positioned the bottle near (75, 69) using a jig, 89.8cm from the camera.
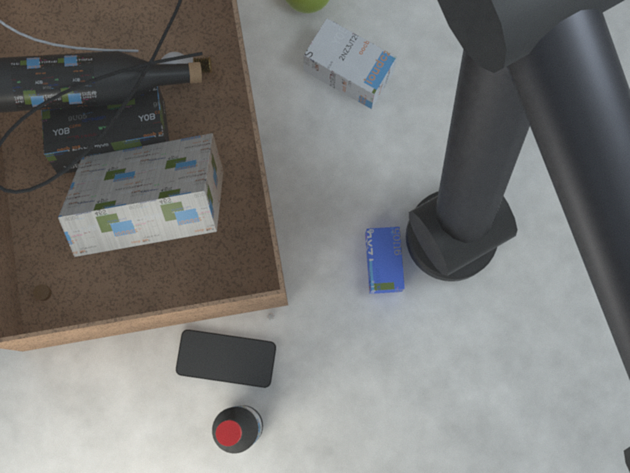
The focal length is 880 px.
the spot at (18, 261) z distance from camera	97.6cm.
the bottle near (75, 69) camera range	89.8cm.
